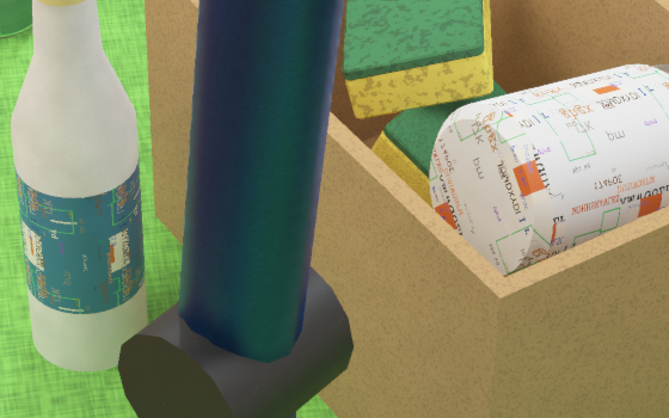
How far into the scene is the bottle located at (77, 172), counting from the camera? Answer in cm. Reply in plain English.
It's roughly 102.3 cm from the lens.
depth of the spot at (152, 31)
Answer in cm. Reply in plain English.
It's roughly 111.6 cm from the lens.
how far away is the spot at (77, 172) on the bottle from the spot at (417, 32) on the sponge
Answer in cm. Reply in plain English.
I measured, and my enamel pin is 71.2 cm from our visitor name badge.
Around 18.4 cm.
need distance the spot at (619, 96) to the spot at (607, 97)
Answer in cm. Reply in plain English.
Somewhere around 0.7 cm.
